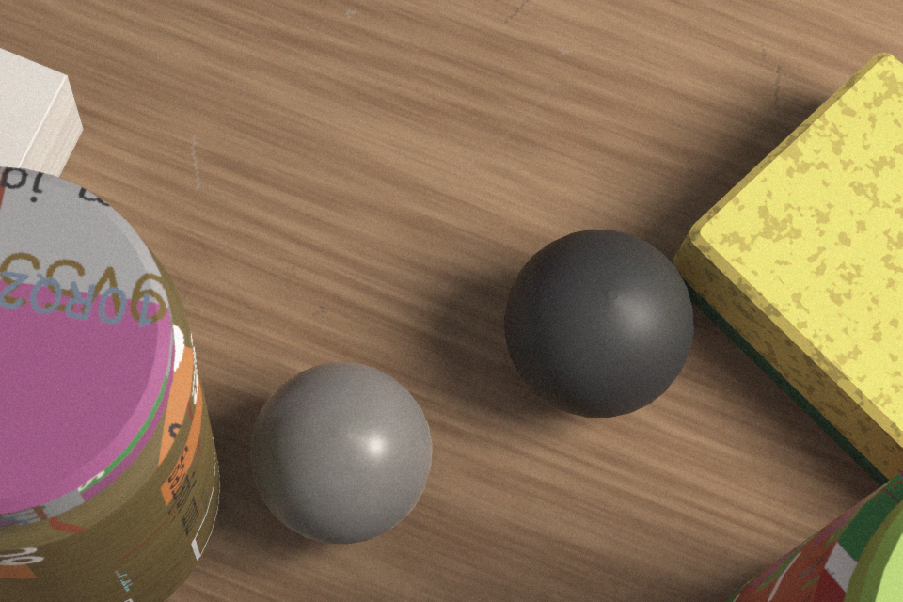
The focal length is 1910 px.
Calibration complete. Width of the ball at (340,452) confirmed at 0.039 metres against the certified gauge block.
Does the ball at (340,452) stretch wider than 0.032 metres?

yes

